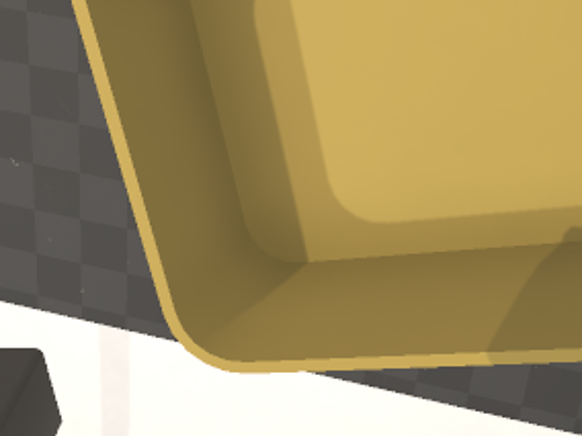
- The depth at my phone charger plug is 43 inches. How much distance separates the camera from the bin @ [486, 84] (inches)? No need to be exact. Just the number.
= 11
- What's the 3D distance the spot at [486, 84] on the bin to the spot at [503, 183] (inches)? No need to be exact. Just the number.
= 2
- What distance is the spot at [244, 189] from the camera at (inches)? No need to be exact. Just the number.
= 13
